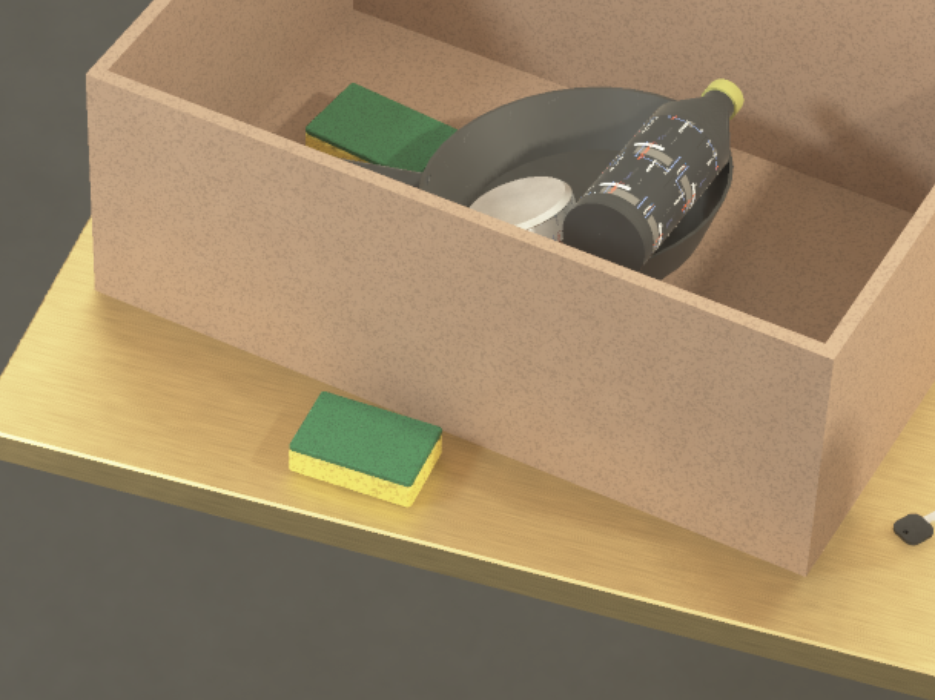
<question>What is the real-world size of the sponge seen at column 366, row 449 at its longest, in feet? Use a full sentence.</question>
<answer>The longest visible dimension of the sponge seen at column 366, row 449 is 0.3 feet.</answer>
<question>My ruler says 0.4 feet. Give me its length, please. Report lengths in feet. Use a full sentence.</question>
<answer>The longest visible dimension of the sponge seen at column 366, row 449 is 0.4 feet.</answer>
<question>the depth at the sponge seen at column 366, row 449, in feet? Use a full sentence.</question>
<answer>The depth of the sponge seen at column 366, row 449 is 12.2 feet.</answer>
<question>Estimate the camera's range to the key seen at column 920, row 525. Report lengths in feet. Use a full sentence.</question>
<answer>Along the camera's viewing axis, the key seen at column 920, row 525 is 12.1 feet out.</answer>
